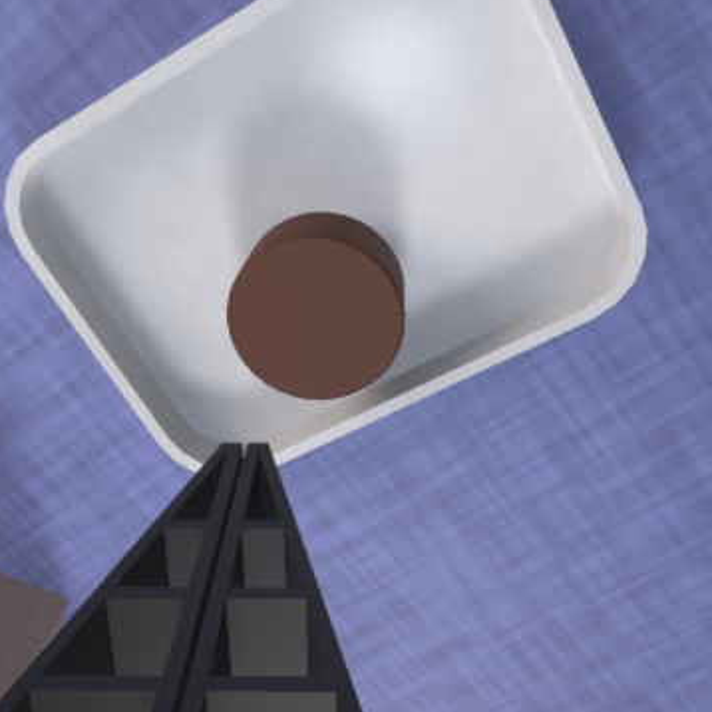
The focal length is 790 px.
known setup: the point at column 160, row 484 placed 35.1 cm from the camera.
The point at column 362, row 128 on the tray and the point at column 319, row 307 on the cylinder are 6.6 cm apart.
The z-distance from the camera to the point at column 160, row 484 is 35.1 cm.
